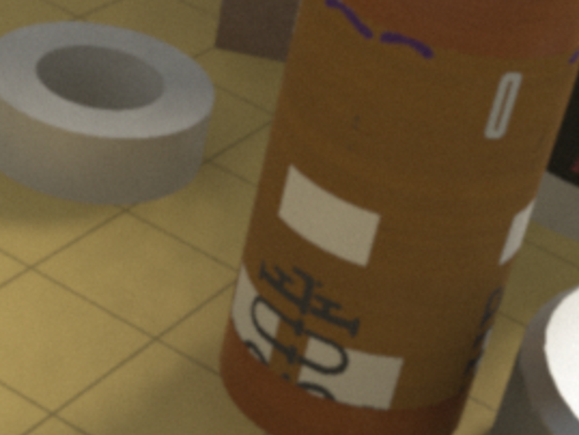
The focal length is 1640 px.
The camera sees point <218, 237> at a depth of 39.6 centimeters.
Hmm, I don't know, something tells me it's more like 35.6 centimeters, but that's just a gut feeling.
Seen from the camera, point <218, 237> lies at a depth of 39.6 centimeters.
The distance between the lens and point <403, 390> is 32.8 centimeters.
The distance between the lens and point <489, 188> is 30.5 centimeters.
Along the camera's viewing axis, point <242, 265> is 34.1 centimeters out.
